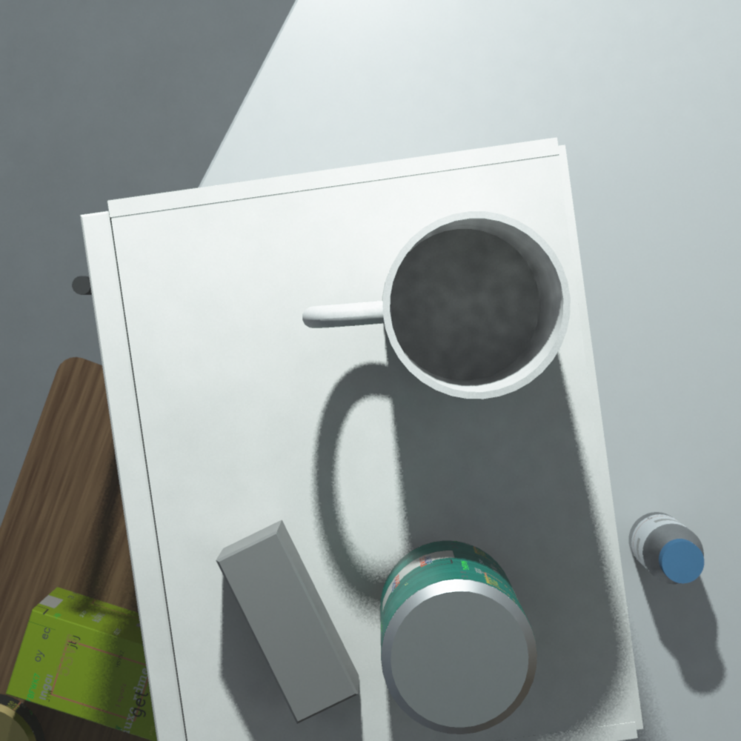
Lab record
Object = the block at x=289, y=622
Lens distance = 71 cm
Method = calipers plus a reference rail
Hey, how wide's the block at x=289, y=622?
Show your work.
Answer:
Depth = 71.0 cm (as stated)
Edges: (255, 638), (323, 604)
Size in pixels = √((323 − 255)² + (638 − 604)²) = 76 px
Focal length ≈ 1640 px
Actual size = depth × size in pixels ÷ focal length = 71.0 × 76 ÷ 1640 = 3.3 cm
